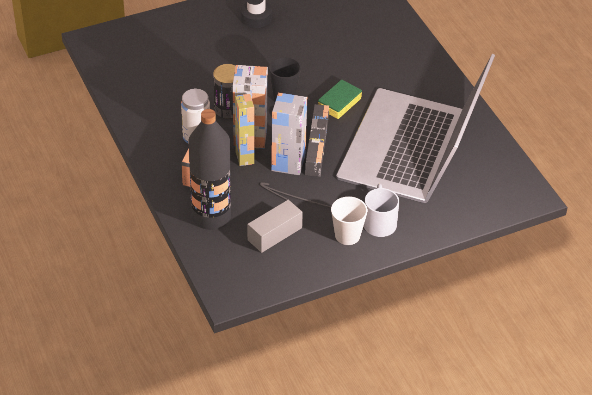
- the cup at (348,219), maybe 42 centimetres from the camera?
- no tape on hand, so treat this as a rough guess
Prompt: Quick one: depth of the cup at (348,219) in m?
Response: 3.33

